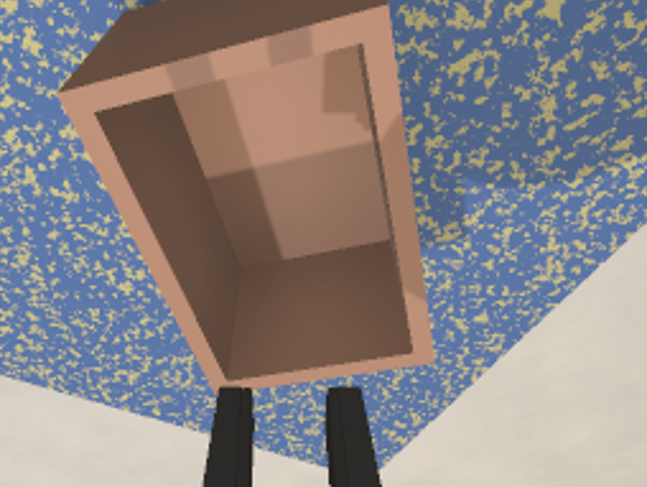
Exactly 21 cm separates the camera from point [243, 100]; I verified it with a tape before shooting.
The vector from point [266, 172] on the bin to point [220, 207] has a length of 3 cm.
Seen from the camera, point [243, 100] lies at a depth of 21 cm.
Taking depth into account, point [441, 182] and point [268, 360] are 10 cm apart.
